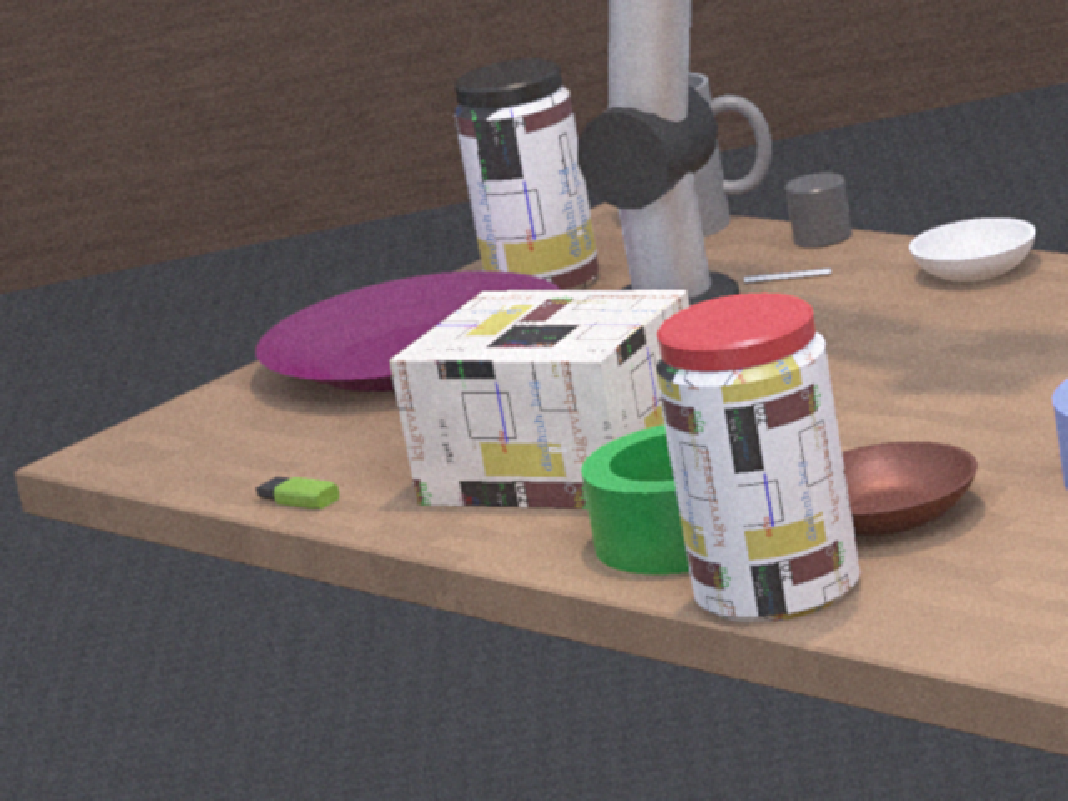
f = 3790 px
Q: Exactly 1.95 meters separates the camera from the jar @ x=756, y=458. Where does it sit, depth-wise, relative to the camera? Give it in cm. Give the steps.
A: Distance from the camera = 195.0 cm, as given
So the depth is 195.0 cm.
